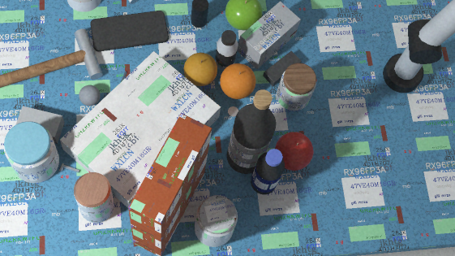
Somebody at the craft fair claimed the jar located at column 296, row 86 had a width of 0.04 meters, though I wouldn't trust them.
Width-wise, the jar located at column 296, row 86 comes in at 0.07 meters.
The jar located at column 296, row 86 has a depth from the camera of 1.51 meters.
